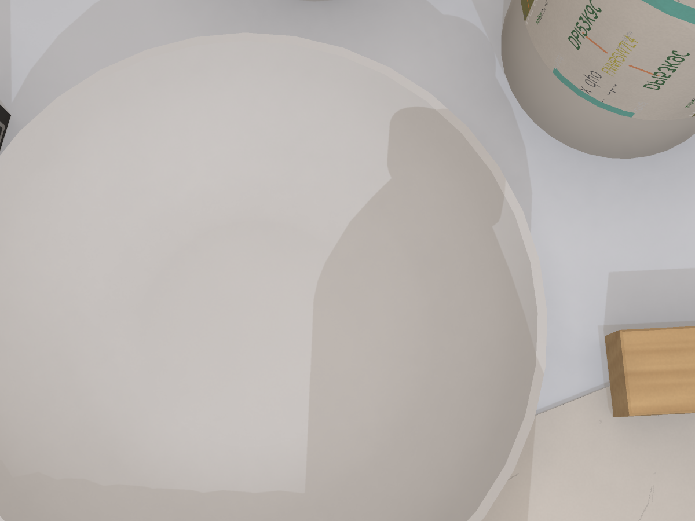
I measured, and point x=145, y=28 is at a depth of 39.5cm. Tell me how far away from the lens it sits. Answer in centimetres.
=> 39.5 cm
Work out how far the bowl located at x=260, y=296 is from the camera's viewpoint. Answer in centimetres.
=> approximately 36.4 cm
